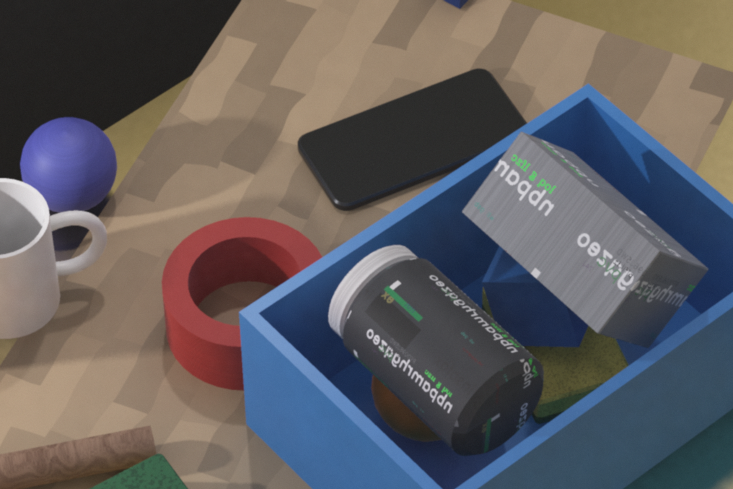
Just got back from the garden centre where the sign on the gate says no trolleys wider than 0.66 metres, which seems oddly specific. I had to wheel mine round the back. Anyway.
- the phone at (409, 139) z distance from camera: 2.24 metres
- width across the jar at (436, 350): 0.08 metres
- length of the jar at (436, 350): 0.15 metres
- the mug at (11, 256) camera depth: 2.08 metres
